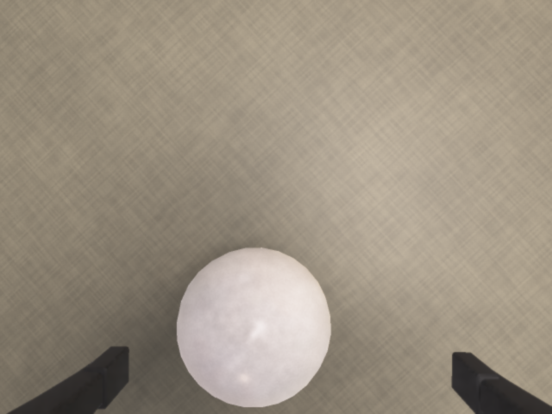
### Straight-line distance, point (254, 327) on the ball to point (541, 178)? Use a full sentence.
As the crow flies, point (254, 327) on the ball to point (541, 178) is 16.4 cm.

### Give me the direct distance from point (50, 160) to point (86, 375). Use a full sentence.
The segment joining point (50, 160) and point (86, 375) has a length of 15.2 cm.

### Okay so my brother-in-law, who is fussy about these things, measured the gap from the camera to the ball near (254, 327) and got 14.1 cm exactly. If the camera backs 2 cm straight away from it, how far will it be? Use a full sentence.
That would be 16.1 cm.

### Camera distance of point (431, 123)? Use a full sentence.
Point (431, 123) has a depth from the camera of 19.8 cm.

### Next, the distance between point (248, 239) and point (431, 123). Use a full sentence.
The vector from point (248, 239) to point (431, 123) has a length of 10.2 cm.

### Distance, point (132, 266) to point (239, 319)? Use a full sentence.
The 3D distance between point (132, 266) and point (239, 319) comes to 8.6 cm.

